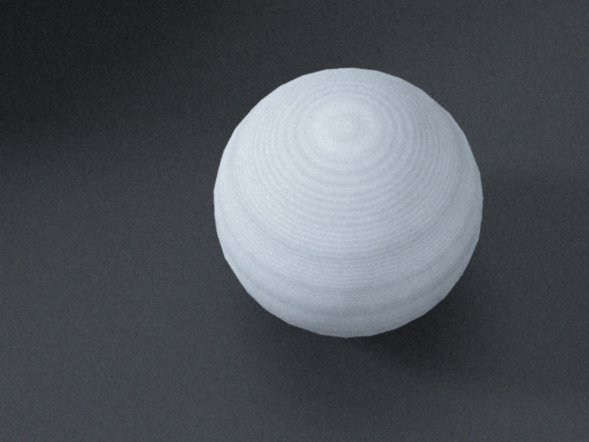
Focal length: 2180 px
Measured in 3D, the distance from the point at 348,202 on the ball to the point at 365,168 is 0.5 centimetres.
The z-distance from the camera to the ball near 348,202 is 30.3 centimetres.
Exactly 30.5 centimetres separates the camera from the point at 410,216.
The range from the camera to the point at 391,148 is 30.5 centimetres.
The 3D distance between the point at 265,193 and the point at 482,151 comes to 5.6 centimetres.
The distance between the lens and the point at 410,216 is 30.5 centimetres.
